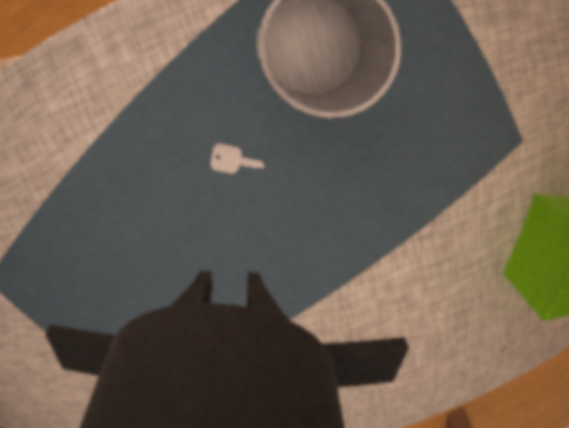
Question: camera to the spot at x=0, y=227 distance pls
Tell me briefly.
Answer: Approximately 30 cm.

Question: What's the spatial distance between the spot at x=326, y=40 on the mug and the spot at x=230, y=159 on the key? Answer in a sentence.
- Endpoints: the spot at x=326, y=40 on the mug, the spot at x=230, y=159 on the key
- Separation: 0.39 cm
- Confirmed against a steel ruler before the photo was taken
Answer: About 12 cm, going by the photo. Is 0.39 cm a typo?

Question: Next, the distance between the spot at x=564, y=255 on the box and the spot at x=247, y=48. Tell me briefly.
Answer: 36 cm

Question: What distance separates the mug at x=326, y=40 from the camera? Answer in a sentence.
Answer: I'd say 25 cm.

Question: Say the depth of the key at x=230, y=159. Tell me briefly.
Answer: Approximately 29 cm.

